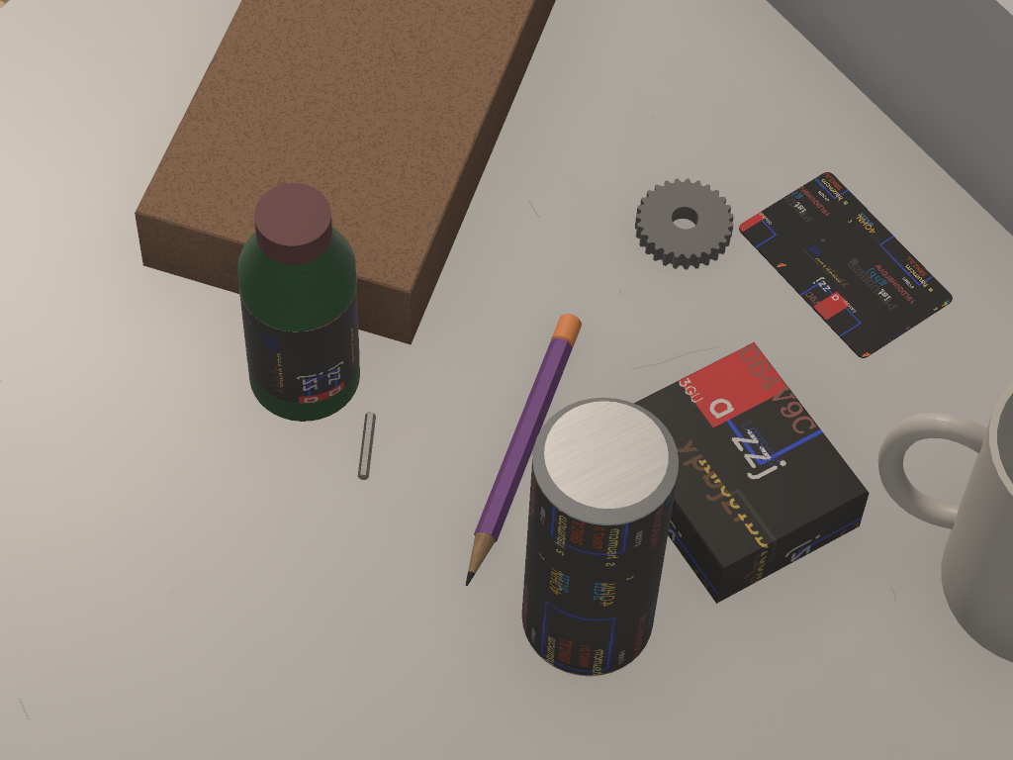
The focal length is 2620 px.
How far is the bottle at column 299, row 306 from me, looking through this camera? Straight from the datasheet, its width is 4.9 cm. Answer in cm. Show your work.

Actual size ~ 4.9 cm (your figure)
Edge pixels: (241, 305), (356, 299)
Size in pixels = sqrt((356 - 241)**2 + (305 - 299)**2) = 115 px
Distance = focal length * actual size / size in pixels = 2620 * 4.9 / 115 = 111.6 cm
